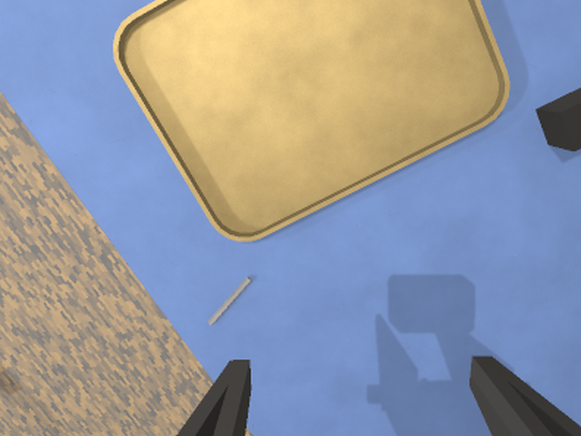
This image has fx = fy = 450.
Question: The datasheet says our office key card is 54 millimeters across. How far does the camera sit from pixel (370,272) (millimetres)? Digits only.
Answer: 400

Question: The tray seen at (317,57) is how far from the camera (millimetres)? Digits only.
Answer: 343

